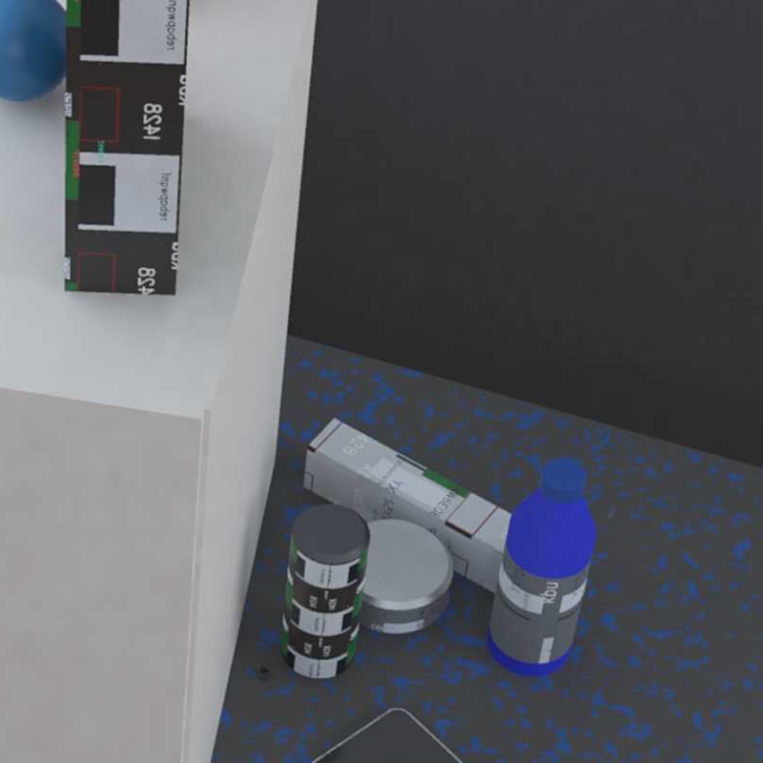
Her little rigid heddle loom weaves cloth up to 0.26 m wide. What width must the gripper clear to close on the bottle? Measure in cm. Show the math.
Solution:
Depth ≈ 180.1 cm
Endpoints: (503, 557), (587, 576)
Size in pixels = √((587 - 503)² + (576 - 557)²) = 86 px
Focal length ≈ 2640 px
Physical size = depth · size in pixels / focal length = 180.1 · 86 / 2640 = 5.9 cm
